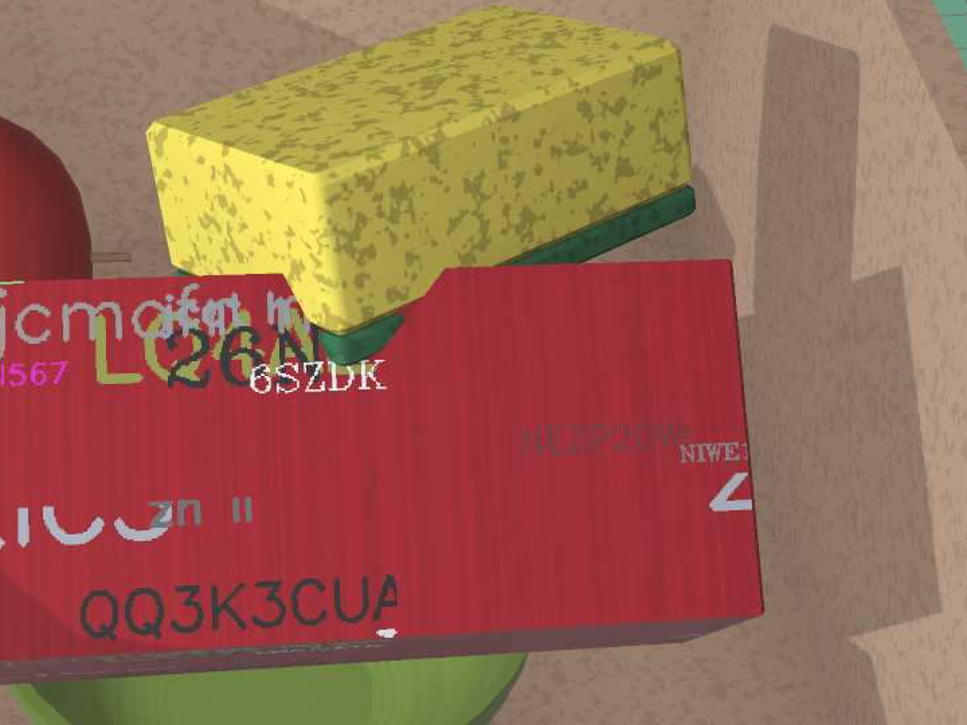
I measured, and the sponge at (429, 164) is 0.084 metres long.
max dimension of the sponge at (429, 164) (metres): 0.084
